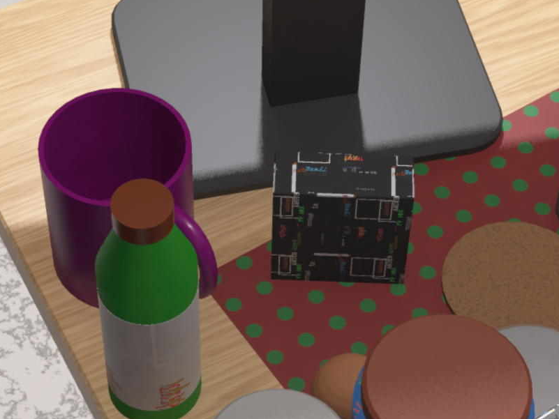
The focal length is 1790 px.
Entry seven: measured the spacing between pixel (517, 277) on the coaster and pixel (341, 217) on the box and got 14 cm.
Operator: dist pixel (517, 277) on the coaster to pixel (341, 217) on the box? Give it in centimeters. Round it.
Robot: 14
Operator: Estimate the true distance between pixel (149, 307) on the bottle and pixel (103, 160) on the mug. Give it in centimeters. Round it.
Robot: 20
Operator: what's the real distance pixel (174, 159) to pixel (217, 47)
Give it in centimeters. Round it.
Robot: 16
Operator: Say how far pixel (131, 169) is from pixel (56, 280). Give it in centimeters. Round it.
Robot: 9
